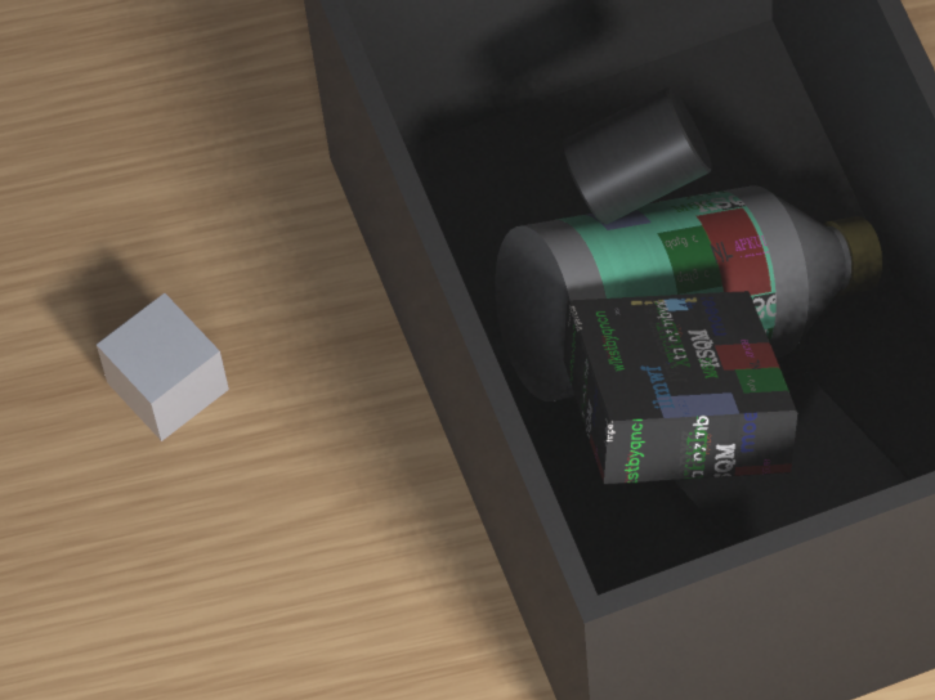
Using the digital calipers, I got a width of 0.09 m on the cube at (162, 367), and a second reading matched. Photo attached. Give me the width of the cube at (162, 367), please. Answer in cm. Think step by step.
Real size ≈ 9.0 cm (your figure)
No estimate is needed, so the answer is 9.0 cm.
